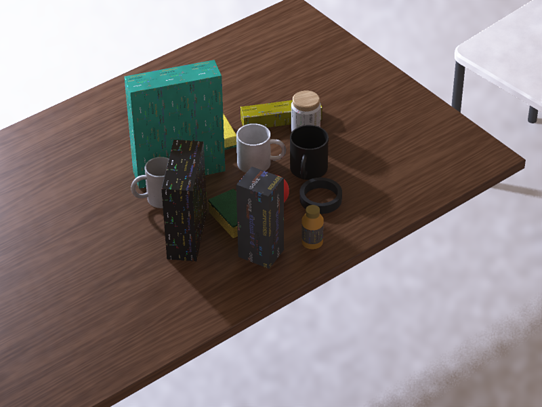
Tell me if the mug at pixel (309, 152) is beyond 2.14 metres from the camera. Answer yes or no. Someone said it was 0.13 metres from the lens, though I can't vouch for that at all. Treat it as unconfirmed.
yes
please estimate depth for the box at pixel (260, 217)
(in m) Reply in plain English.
Its depth is about 3.1 metres.
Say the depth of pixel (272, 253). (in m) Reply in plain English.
About 3.17 metres.
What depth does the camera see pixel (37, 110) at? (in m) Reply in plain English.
Its depth is about 4.65 metres.
